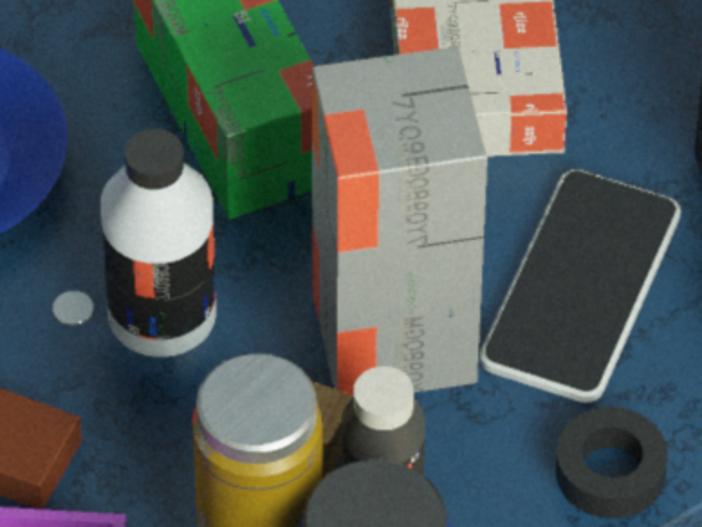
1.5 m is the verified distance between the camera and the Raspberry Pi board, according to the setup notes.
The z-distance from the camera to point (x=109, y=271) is 2.4 m.
